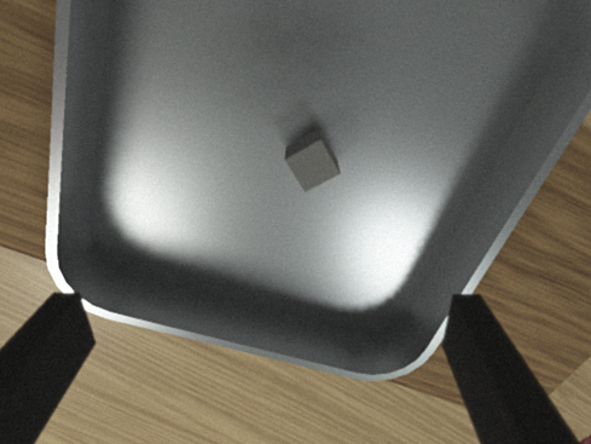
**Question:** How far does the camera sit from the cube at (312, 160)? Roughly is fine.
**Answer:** 24 cm

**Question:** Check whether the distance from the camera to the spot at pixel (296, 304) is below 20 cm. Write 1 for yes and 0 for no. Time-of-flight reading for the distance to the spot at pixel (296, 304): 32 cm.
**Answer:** 0

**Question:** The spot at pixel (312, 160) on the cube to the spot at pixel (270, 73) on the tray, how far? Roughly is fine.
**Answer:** 6 cm

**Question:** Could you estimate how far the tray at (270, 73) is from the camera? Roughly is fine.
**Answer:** 24 cm

